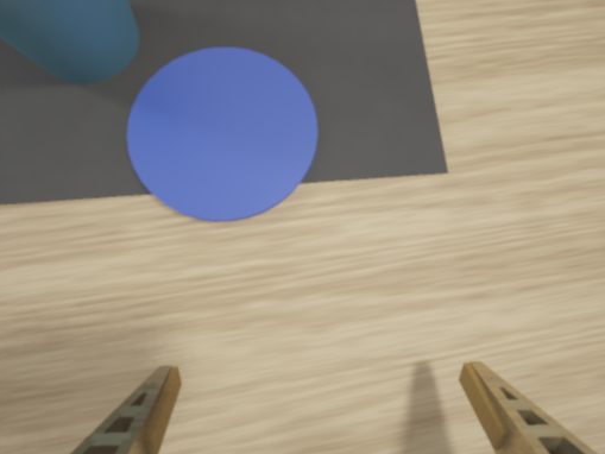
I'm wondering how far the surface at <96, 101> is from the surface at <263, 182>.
3.7 inches

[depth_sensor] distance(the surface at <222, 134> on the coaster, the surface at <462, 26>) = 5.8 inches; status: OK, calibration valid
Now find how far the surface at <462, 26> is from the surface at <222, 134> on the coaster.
5.8 inches

